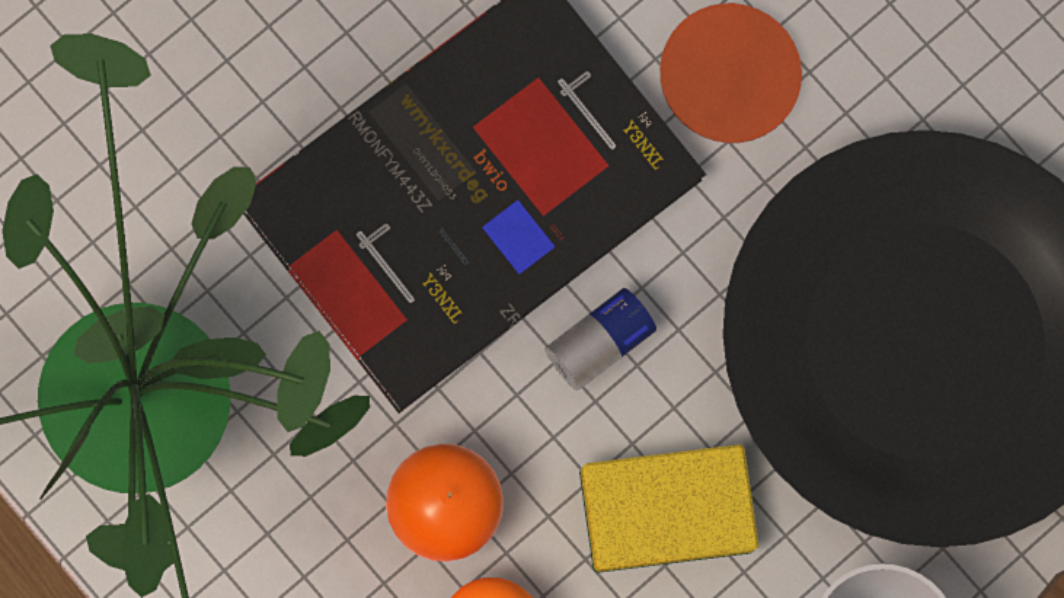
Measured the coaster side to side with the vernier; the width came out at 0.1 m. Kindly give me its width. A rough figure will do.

0.1 m

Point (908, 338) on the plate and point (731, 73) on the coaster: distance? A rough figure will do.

0.2 m

